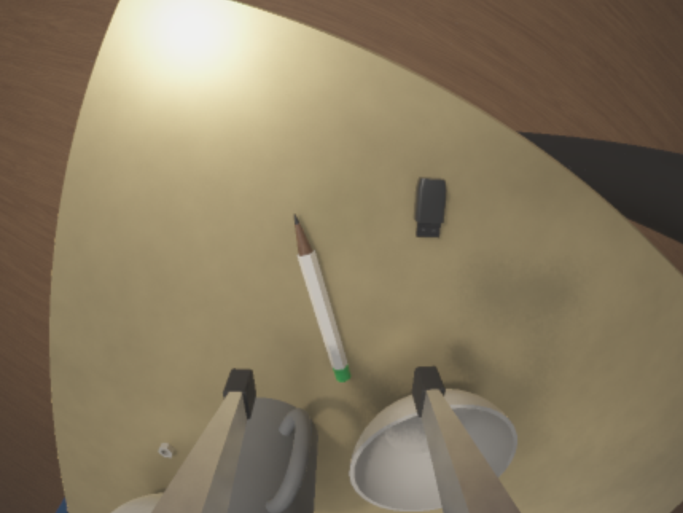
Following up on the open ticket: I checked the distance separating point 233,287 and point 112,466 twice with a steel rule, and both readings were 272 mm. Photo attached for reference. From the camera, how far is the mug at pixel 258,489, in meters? 0.179
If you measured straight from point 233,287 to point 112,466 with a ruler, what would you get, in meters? 0.272
